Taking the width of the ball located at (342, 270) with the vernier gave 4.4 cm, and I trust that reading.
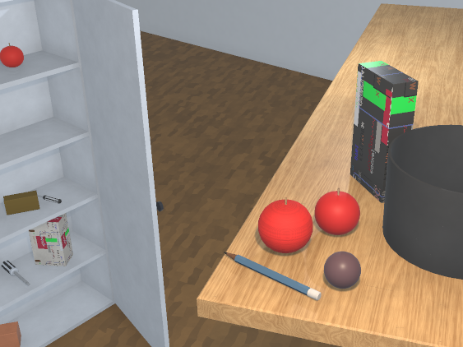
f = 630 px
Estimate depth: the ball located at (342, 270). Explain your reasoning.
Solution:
Real size = 4.4 cm (as stated)
Edges: (324, 270), (360, 270)
Size in pixels = 360 - 324 = 36 px
Depth = focal length × real size / size in pixels = 630 × 4.4 / 36 = 77.0 cm
